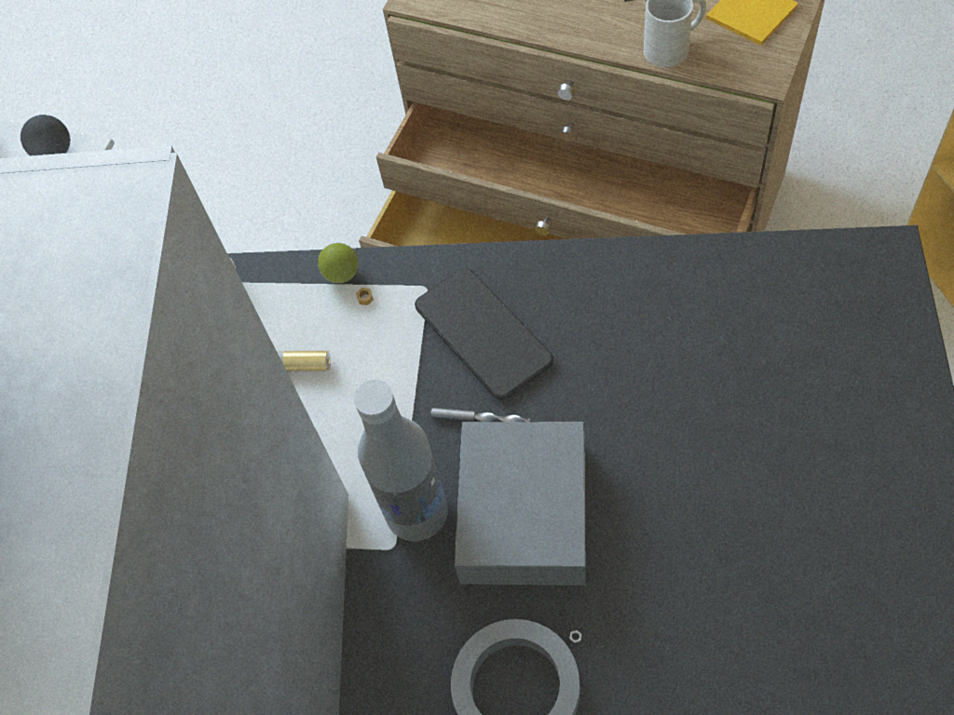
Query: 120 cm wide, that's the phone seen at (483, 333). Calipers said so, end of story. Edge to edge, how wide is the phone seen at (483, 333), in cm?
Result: That 120 cm doesn't fit this picture. I'd estimate 7.4 cm.
